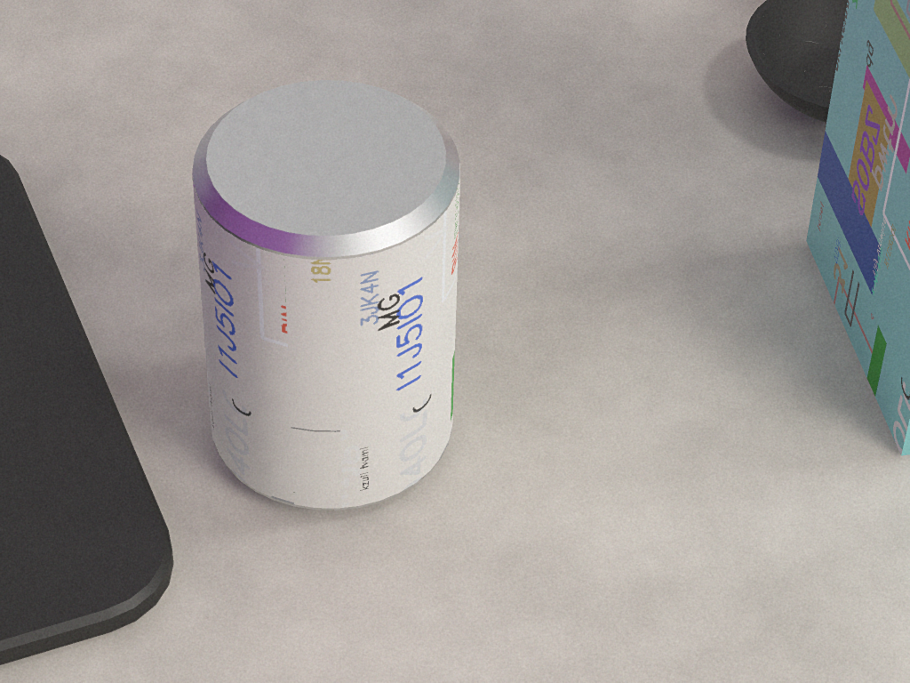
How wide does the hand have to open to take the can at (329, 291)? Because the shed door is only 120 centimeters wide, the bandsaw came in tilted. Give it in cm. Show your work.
Depth ≈ 66.8 cm
Edge pixels: (201, 295), (456, 295)
Size in the image = 456 − 201 = 255 px
Focal length ≈ 2360 px
Real size = depth × size in the image / focal length = 66.8 × 255 / 2360 = 7.2 cm
